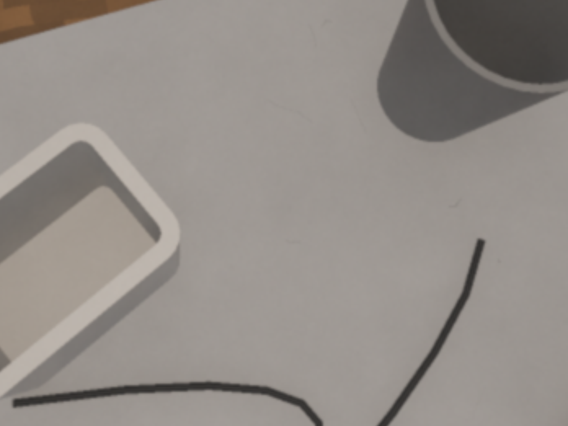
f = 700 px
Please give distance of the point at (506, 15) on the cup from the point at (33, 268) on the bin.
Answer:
23.8 centimetres
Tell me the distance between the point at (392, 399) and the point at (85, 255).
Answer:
15.1 centimetres
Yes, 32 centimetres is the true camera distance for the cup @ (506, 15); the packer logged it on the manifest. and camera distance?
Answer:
32 centimetres
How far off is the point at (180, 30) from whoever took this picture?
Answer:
34.1 centimetres
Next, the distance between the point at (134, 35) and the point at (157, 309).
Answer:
13.4 centimetres
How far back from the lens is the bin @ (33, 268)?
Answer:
30.8 centimetres
